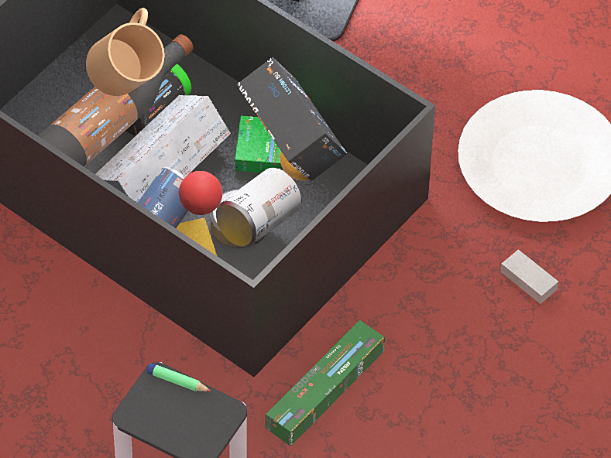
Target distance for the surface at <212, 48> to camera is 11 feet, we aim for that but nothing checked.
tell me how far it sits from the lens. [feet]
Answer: Depth: 14.8 feet.
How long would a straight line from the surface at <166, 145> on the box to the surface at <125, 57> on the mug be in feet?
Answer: Close to 0.5 feet.
